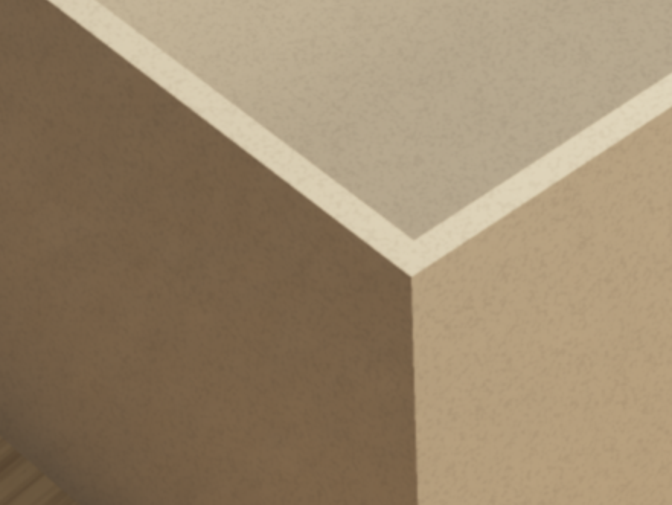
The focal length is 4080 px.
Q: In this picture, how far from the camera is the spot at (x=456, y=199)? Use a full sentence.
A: The distance from the camera to the spot at (x=456, y=199) is 138.4 cm.
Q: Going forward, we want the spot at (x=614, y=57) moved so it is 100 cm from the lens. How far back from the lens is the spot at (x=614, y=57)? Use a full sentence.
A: In camera coordinates, the spot at (x=614, y=57) has a depth of 143.3 cm.
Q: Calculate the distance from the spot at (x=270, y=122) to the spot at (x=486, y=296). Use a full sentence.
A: The 3D distance between the spot at (x=270, y=122) and the spot at (x=486, y=296) comes to 34.5 cm.
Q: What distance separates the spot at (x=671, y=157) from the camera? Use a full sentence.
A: The z-distance from the camera to the spot at (x=671, y=157) is 110.7 cm.
